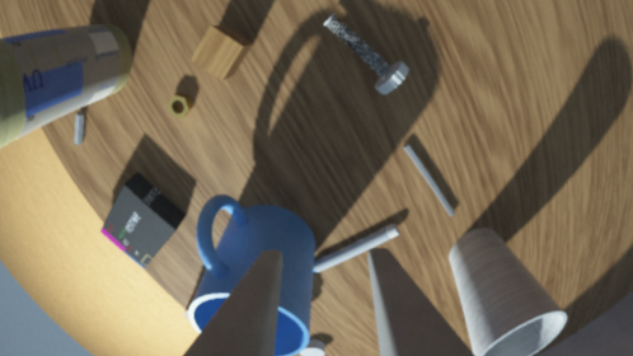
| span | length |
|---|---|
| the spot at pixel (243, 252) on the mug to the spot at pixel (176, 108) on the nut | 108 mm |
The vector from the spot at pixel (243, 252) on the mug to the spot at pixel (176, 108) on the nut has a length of 108 mm.
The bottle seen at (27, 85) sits 87 mm from the camera.
